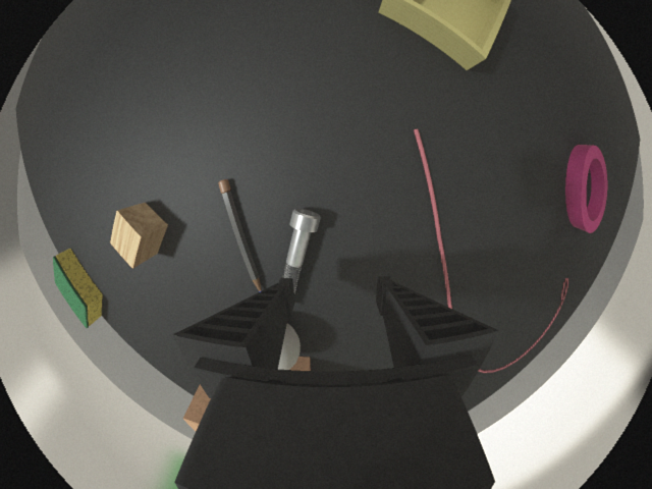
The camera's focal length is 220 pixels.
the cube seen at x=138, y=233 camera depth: 0.12 metres
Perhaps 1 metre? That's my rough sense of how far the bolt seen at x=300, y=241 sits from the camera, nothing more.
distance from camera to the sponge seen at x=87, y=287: 0.165 metres
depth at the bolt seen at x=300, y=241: 0.14 metres
